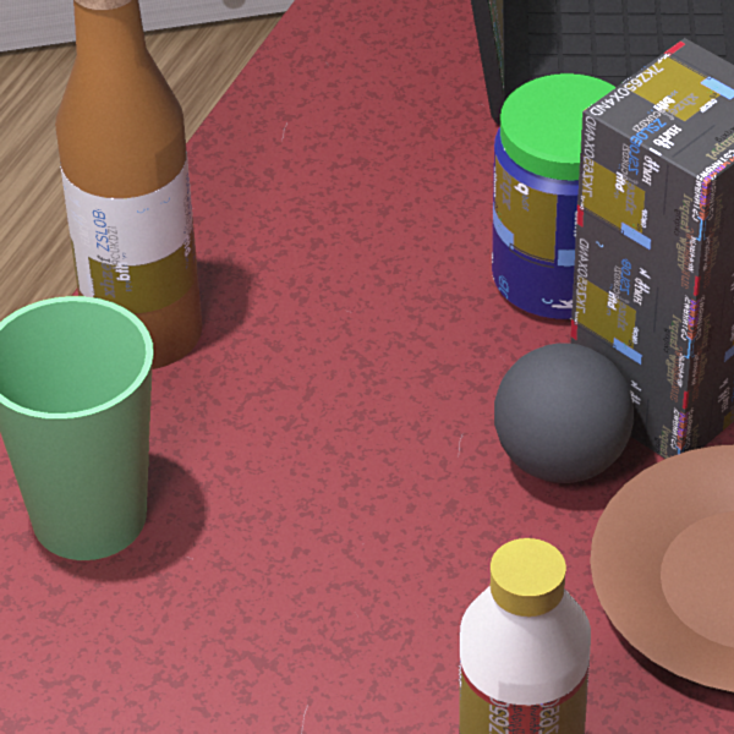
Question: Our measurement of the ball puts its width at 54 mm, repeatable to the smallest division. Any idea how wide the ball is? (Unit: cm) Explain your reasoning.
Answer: Real size ≈ 5.4 cm (as stated)
No estimate is needed, so the answer is 5.4 cm.
